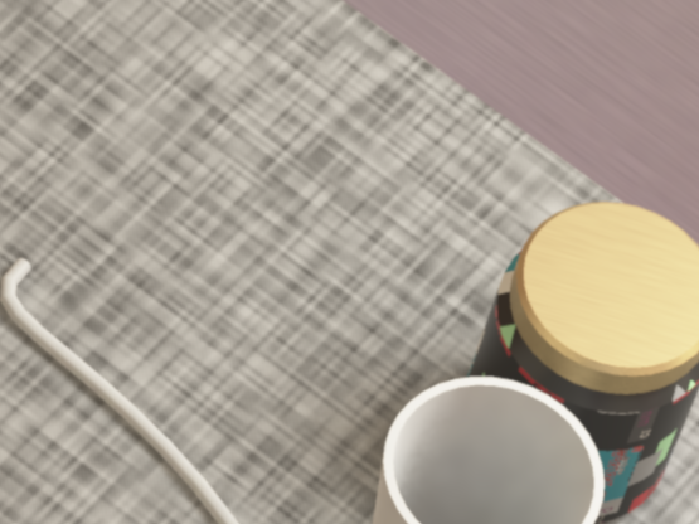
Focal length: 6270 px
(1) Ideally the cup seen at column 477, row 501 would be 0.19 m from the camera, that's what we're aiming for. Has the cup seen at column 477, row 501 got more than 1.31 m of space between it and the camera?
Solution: Yes
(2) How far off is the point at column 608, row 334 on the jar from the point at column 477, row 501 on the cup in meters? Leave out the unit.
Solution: 0.07
